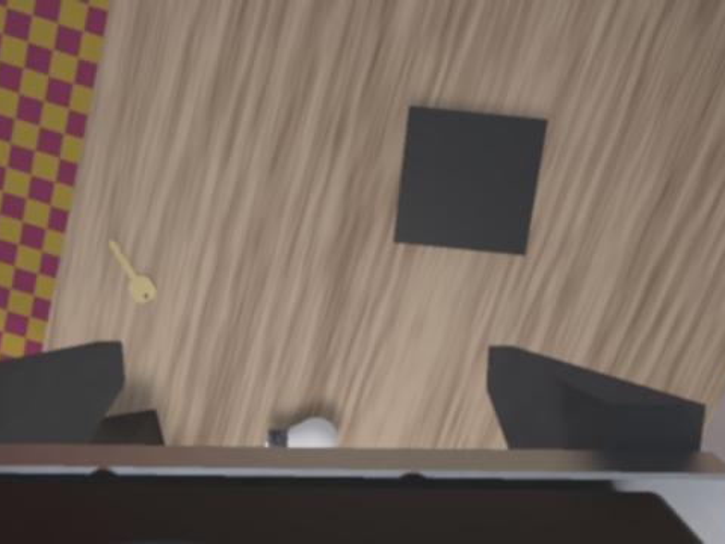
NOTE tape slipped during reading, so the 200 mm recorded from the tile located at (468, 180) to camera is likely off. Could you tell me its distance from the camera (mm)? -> 411 mm.
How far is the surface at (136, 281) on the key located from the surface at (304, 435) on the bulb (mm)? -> 169 mm.
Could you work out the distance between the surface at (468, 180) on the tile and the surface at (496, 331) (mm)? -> 116 mm.
